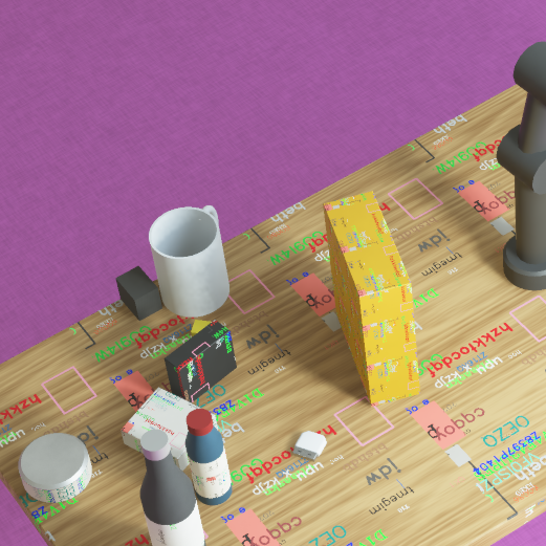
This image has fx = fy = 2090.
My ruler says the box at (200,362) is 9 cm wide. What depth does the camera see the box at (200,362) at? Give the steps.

Actual span = 9.0 cm (from the question)
Opposite edges: (170, 386), (231, 339)
Apparent span = √((231 - 170)² + (386 - 339)²) = 77 px
Depth = focal length × actual span / apparent span = 2090 × 9.0 / 77 = 244.3 cm
